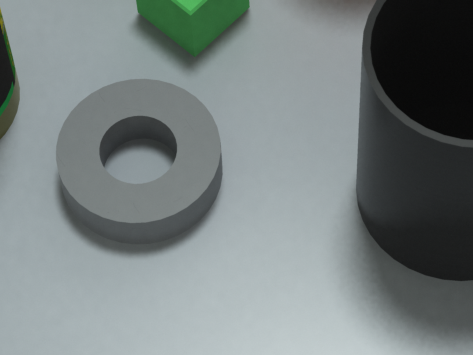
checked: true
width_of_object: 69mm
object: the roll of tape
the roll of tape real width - 69mm.
